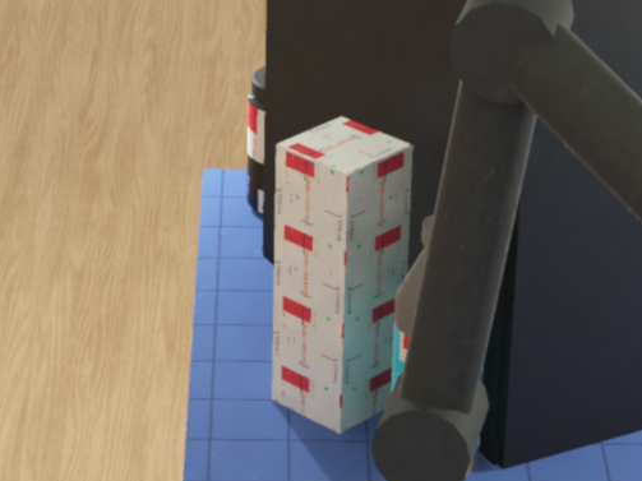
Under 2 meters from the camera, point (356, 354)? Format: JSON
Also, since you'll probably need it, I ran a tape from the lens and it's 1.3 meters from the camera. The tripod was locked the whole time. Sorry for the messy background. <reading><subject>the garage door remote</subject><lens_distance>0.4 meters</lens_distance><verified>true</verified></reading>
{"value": true}
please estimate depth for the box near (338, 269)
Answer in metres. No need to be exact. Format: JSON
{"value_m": 1.3}
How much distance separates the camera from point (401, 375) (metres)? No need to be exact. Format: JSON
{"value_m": 1.2}
